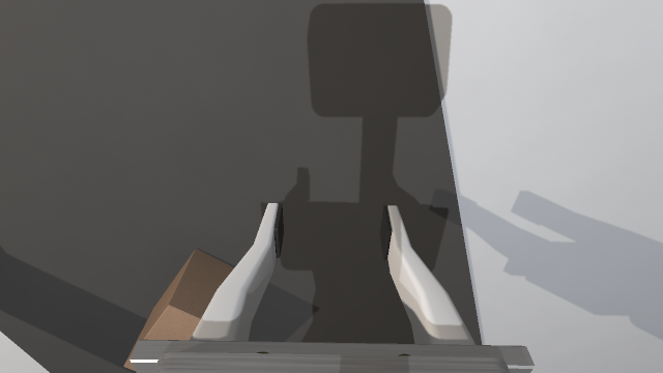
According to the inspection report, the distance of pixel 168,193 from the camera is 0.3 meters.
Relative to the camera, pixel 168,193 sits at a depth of 0.3 meters.
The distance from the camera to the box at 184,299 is 0.288 meters.
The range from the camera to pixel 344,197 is 0.299 meters.
